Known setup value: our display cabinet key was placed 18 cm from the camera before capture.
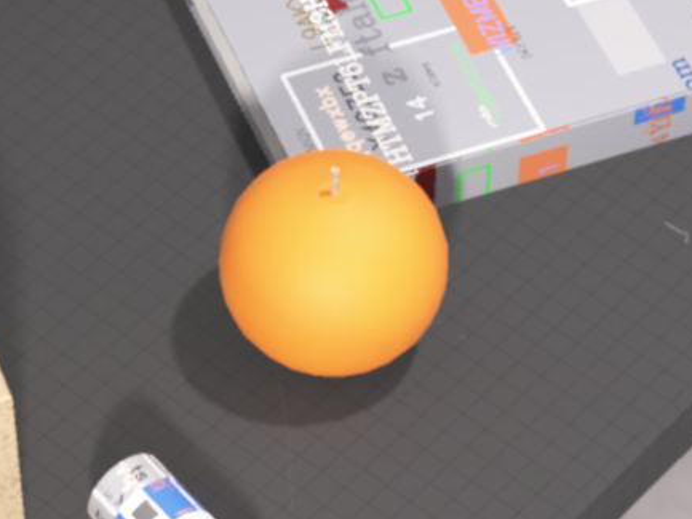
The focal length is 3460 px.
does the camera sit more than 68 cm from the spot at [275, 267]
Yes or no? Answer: Yes.
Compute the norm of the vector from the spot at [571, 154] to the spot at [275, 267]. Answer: 14 cm.
